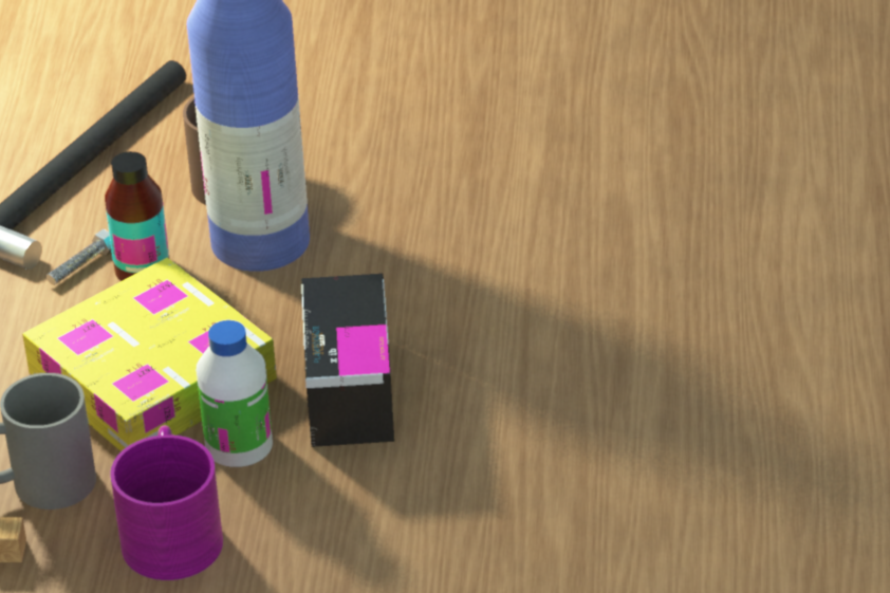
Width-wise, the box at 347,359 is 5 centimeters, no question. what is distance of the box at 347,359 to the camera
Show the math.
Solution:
Physical size ~ 5.0 cm (from the question)
Edge pixels: (304, 362), (389, 357)
Apparent size = sqrt((389 - 304)**2 + (362 - 357)**2) = 85 px
Focal length ~ 2880 px
Distance = focal length * physical size / apparent size = 2880 * 5.0 / 85 = 169.4 cm
